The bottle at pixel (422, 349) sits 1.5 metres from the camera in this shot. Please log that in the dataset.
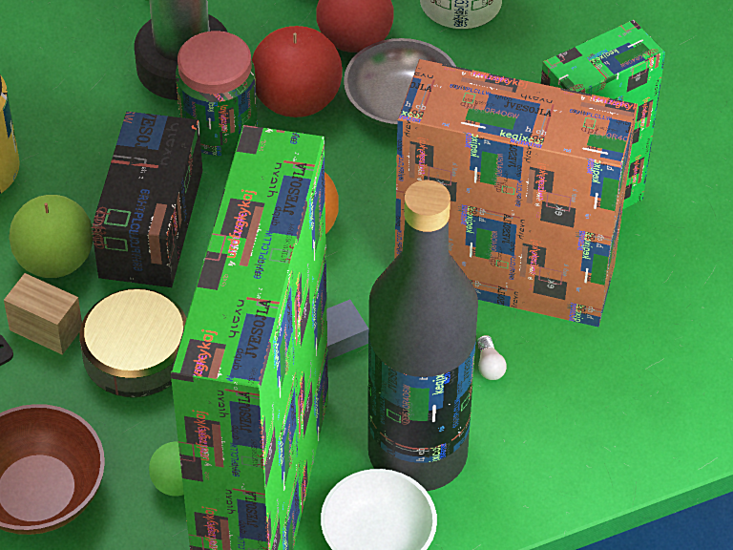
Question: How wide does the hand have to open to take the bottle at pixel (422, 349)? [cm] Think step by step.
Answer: Depth ~ 150.0 cm (given)
Opposite edges: (368, 335), (475, 336)
Size in the image = sqrt((475 - 368)**2 + (336 - 335)**2) = 107 px
Focal length ~ 2190 px
True size = depth * size in the image / focal length = 150.0 * 107 / 2190 = 7.3 cm
